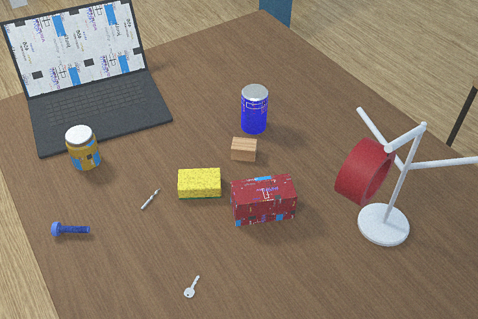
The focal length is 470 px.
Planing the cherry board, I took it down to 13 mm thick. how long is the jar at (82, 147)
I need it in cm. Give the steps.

Depth ≈ 110.9 cm
Edges: (75, 126), (90, 169)
Apparent size = sqrt((90 - 75)^2 + (169 - 126)^2) = 46 px
True size = depth * apparent size / focal length = 110.9 * 46 / 470 = 10.9 cm
